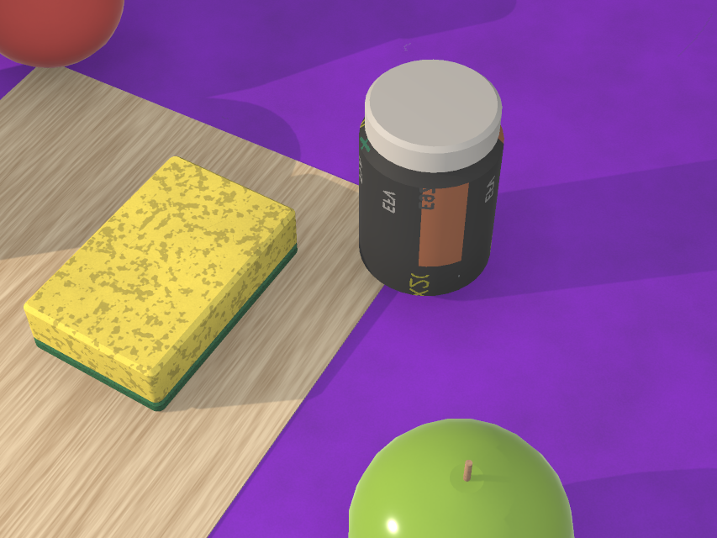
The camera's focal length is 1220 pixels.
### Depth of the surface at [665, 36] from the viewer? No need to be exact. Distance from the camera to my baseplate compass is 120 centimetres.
69 centimetres

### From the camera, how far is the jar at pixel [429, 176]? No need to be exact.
51 centimetres

